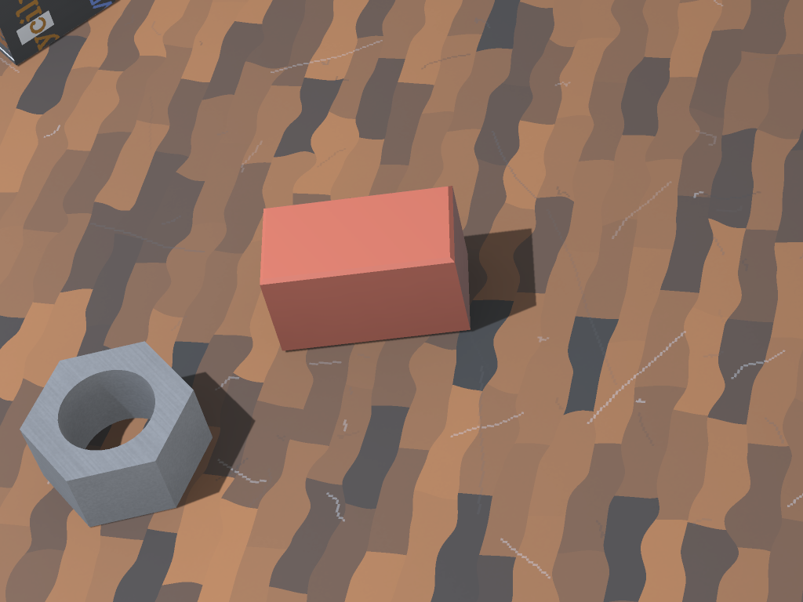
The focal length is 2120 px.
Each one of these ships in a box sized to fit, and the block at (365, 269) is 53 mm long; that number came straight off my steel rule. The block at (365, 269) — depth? The camera is 512 mm from the block at (365, 269).
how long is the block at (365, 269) 53 mm end to end.
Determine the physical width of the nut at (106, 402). 42 mm
